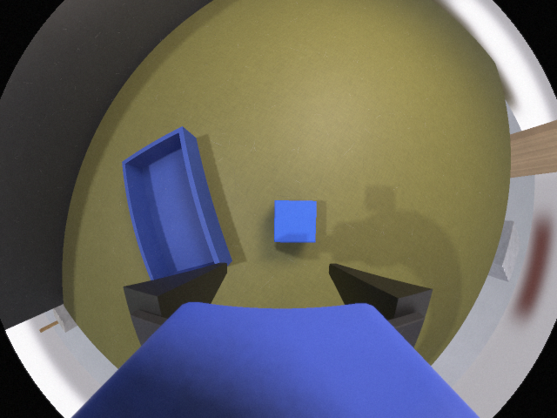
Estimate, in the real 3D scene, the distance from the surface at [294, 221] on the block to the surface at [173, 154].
Roughly 20 cm in a straight line.
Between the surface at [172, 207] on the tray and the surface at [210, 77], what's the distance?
I'd say 22 cm.
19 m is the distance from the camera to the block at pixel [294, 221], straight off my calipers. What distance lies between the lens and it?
I think there's been a mix-up: it looks like 19 cm, not 19 m.
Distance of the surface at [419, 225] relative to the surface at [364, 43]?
Straight line: 36 cm.
